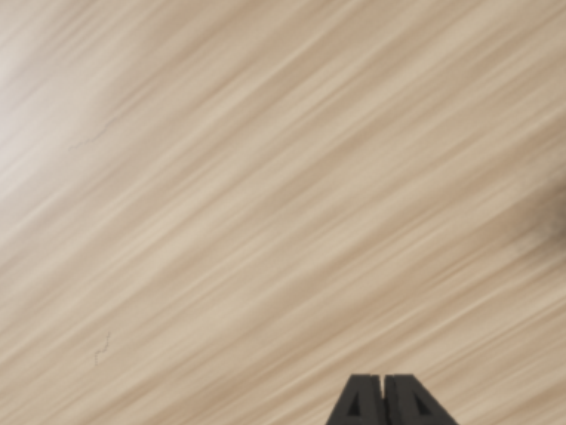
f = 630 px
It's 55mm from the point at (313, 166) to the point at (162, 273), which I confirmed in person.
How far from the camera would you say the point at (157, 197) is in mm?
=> 179mm.
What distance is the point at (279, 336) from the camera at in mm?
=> 190mm.
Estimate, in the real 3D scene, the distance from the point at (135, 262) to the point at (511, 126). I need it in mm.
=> 112mm.
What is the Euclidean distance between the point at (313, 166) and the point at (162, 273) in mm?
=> 55mm.
